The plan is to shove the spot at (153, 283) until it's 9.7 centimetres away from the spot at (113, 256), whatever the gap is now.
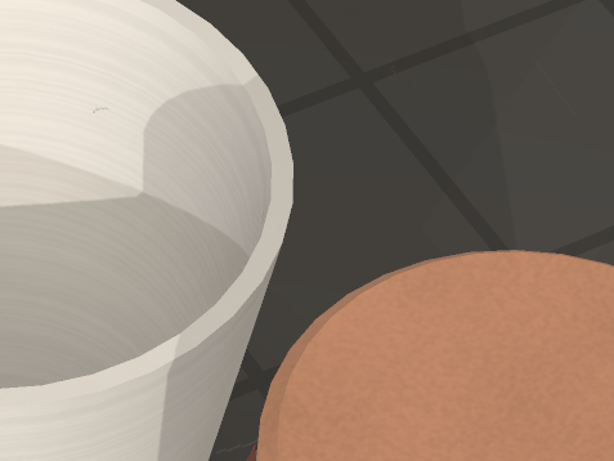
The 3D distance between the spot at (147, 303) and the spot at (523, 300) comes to 13.8 centimetres.
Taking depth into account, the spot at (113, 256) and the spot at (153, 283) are 0.8 centimetres apart.
